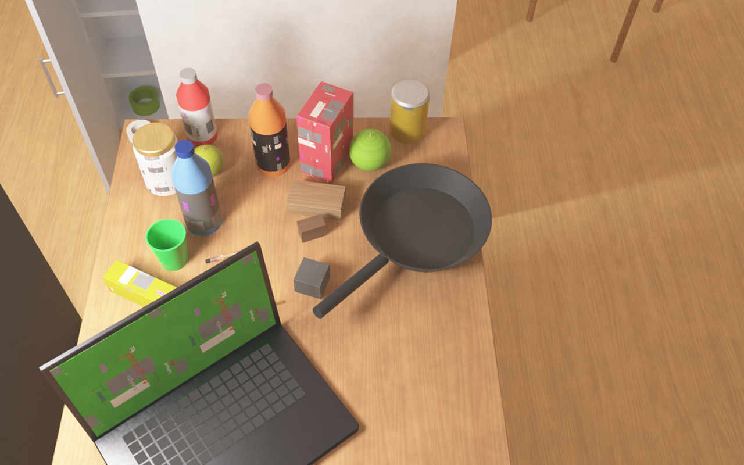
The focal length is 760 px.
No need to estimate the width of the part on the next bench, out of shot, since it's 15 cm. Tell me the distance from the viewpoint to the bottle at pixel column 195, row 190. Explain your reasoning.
True size ~ 6.4 cm
Edges: (176, 193), (213, 182)
Size in the image = sqrt((213 - 176)**2 + (193 - 182)**2) = 39 px
Distance from the camera = focal length * true size / size in the image = 760 * 6.4 / 39 = 124.7 cm
